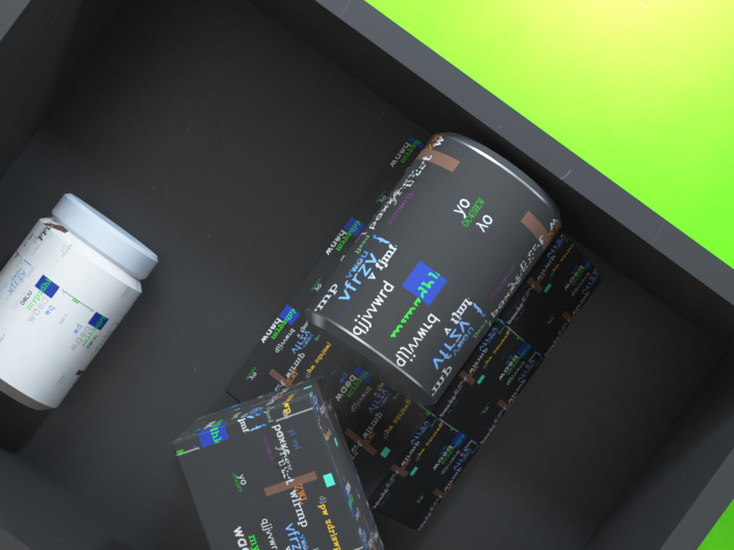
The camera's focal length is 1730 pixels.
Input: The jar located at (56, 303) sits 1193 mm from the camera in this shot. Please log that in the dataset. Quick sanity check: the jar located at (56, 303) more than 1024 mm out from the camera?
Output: yes
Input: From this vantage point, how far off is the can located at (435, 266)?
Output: 1047 mm
